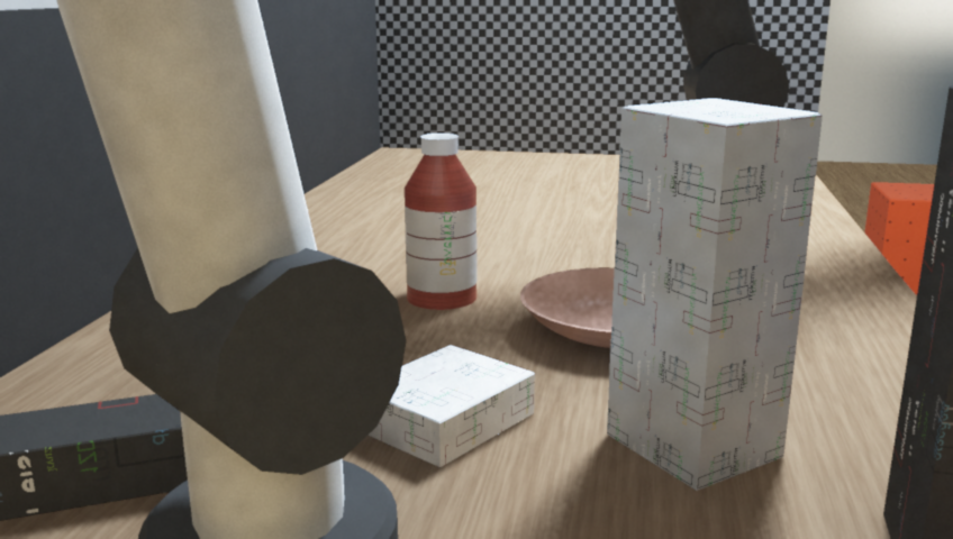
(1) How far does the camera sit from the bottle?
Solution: Depth: 725 mm.
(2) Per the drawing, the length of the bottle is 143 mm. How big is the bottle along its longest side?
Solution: 143 mm.
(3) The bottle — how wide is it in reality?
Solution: 58 mm wide.
